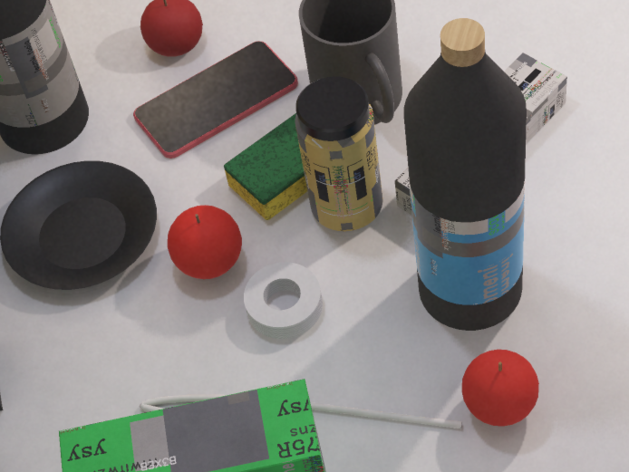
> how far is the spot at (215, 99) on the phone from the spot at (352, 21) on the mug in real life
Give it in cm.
14.9
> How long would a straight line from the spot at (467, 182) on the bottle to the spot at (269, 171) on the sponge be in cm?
28.9
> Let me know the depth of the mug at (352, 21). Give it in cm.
133
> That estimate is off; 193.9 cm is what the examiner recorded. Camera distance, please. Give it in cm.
193.9
